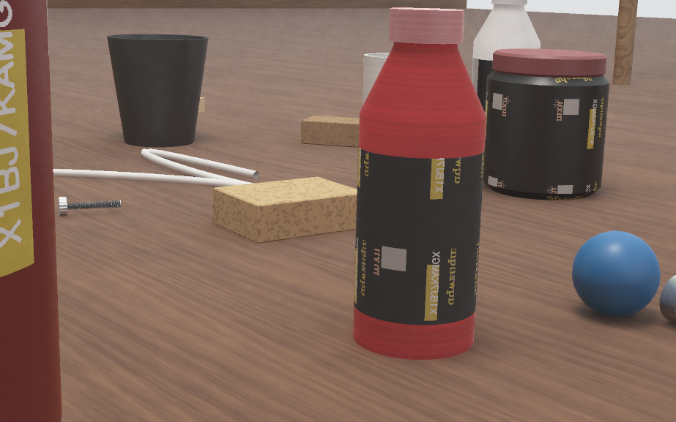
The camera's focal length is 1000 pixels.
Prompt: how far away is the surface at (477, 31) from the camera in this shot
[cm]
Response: 316.2cm.

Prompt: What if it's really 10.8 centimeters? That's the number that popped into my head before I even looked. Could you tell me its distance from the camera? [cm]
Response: 316.2cm.

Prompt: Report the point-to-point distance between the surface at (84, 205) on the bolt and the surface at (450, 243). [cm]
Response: 31.3cm.

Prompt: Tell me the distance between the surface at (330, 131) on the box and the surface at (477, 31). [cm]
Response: 233.5cm.

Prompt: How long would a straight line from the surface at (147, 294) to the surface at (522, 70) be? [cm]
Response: 34.1cm.

